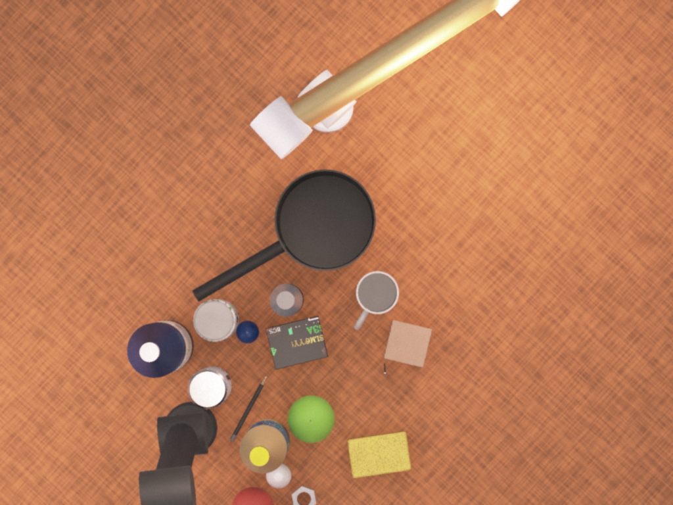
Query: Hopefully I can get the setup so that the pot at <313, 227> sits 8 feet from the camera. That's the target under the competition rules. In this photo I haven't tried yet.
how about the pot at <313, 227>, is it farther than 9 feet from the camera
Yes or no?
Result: yes
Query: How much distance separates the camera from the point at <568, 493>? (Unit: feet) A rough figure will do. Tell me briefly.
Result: It's roughly 11 feet from the lens.
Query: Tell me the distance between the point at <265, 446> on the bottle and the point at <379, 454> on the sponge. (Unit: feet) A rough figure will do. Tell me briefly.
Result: About 1 foot.
